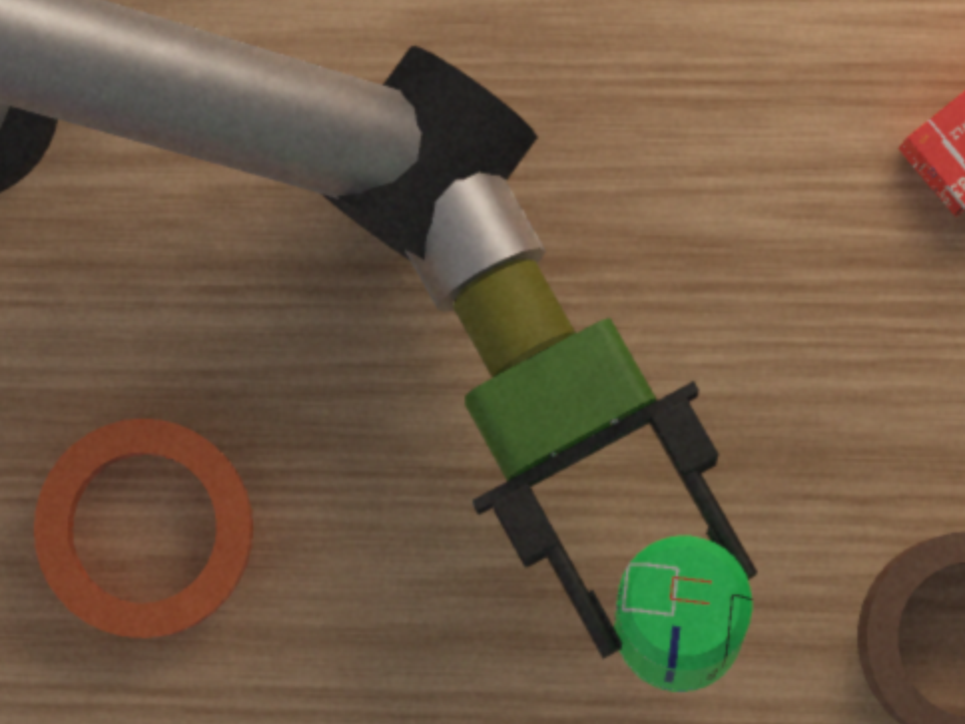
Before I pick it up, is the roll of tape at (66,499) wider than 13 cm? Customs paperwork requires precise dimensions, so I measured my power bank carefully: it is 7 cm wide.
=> No.
